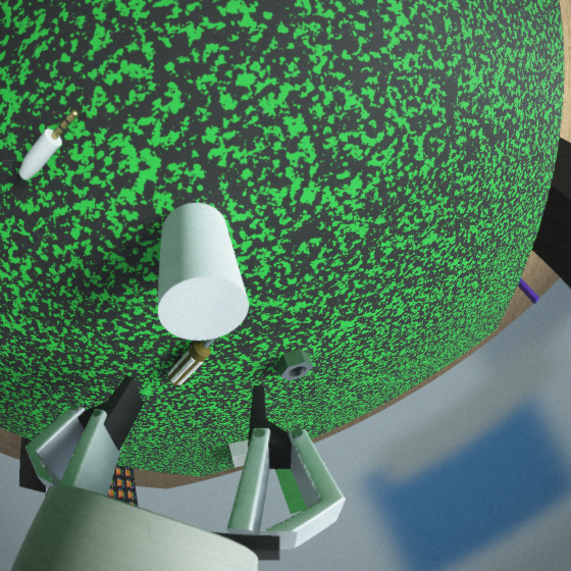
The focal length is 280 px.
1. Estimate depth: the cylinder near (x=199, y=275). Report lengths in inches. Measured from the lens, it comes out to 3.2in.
3.2in
